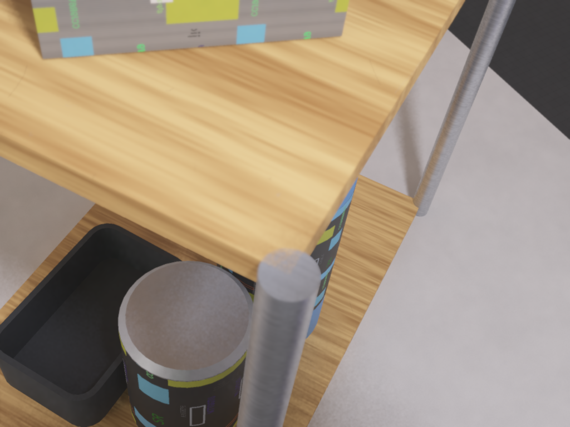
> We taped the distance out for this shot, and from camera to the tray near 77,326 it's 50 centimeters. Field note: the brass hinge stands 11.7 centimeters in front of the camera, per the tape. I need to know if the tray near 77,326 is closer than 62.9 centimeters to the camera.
Yes
